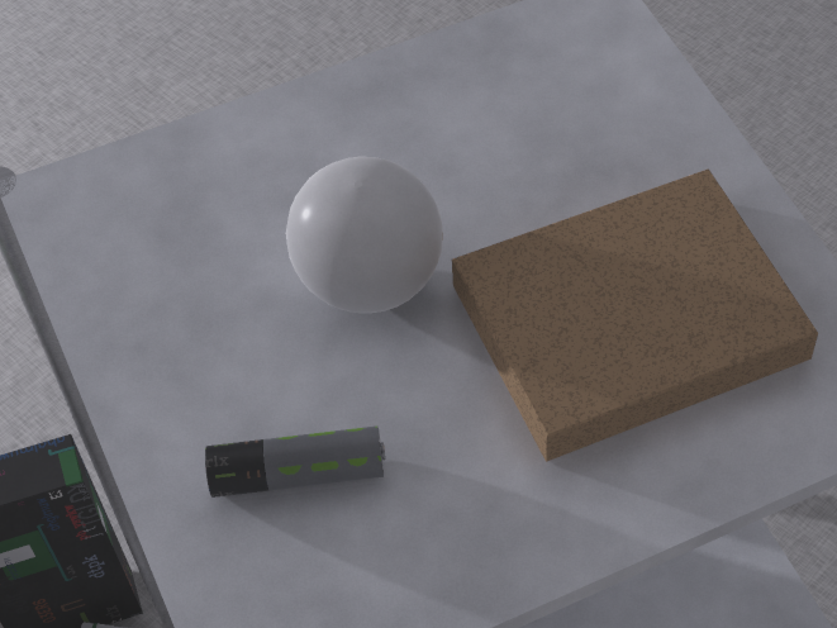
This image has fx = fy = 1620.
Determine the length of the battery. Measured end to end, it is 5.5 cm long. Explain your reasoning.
Real size ≈ 5.5 cm, as given
Answer: 5.5 cm
